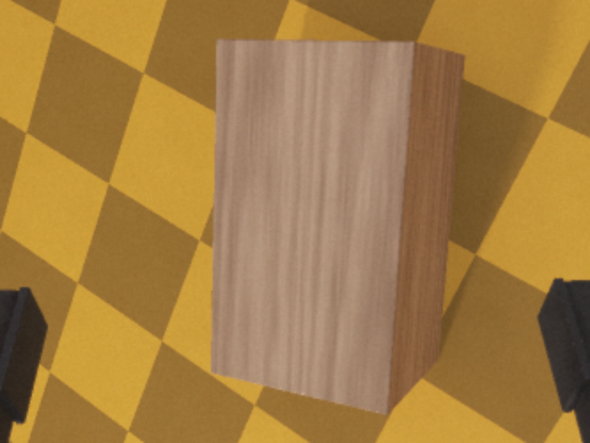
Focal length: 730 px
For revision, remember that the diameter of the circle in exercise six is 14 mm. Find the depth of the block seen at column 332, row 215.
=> Roughly 182 mm
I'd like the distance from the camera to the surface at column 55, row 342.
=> Roughly 297 mm
